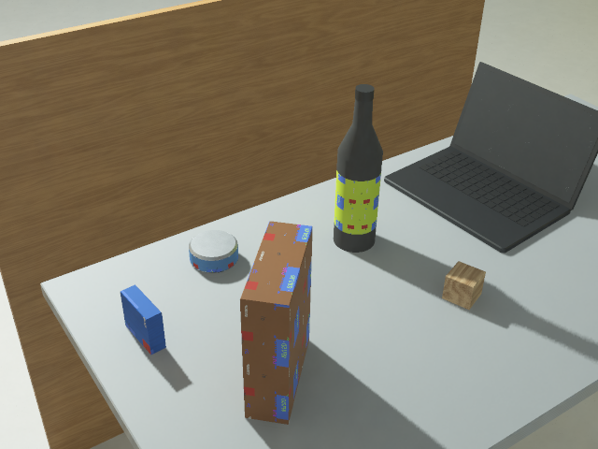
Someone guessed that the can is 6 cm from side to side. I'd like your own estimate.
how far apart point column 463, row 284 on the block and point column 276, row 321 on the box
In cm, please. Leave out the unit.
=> 40.6
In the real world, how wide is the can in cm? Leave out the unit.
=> 8.2
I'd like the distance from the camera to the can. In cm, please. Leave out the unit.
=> 129.2
